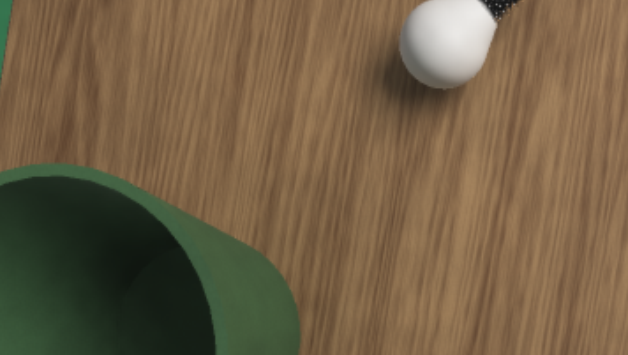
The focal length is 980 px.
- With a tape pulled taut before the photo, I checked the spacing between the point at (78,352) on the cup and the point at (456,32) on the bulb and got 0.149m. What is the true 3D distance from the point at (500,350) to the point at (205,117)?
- 0.12m
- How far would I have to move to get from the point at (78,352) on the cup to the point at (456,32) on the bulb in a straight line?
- 0.149m
